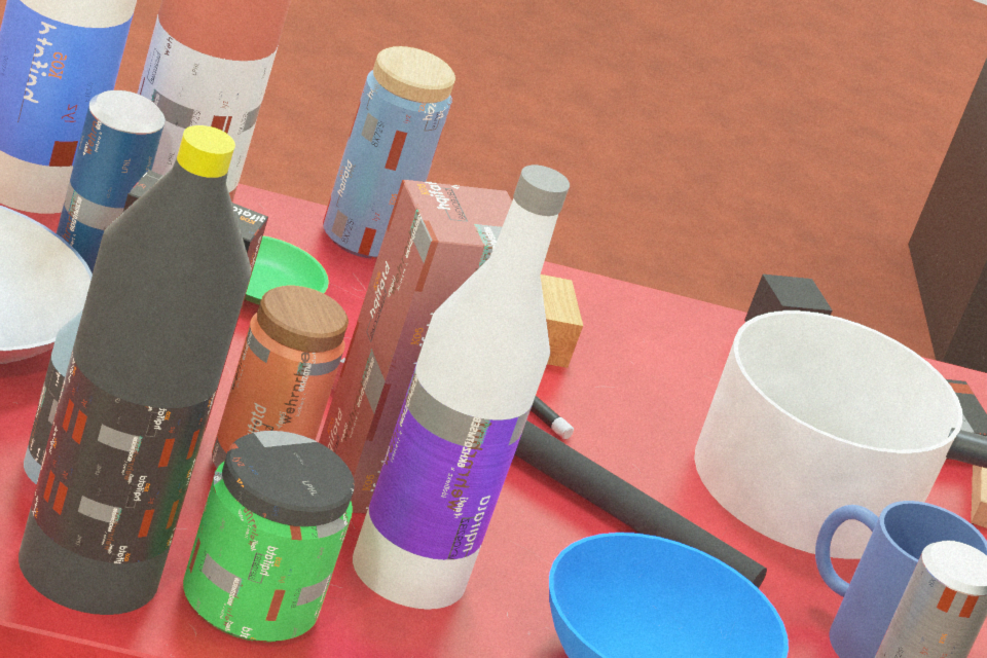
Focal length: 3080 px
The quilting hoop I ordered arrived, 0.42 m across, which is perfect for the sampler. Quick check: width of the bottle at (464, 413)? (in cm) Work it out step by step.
Distance from the camera ≈ 189.8 cm
Opposite edges: (415, 366), (530, 404)
Apparent size = sqrt((530 - 415)^2 + (404 - 366)^2) = 121 px
Actual size = distance from the camera * apparent size / focal length = 189.8 * 121 / 3080 = 7.5 cm
